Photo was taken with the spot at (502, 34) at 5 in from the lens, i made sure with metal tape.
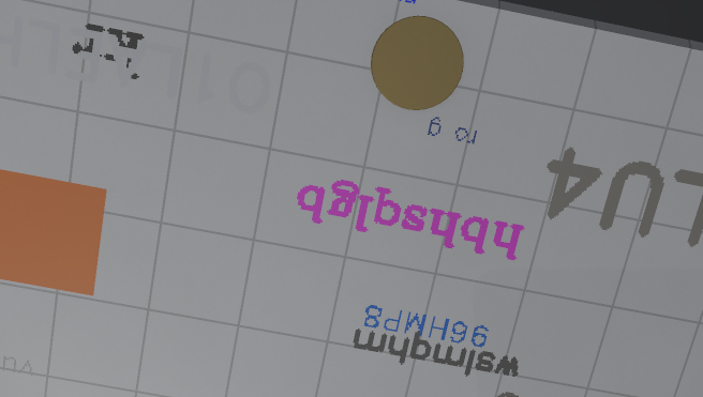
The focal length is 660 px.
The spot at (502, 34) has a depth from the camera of 5 in.
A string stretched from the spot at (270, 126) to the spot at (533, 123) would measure 2 in.
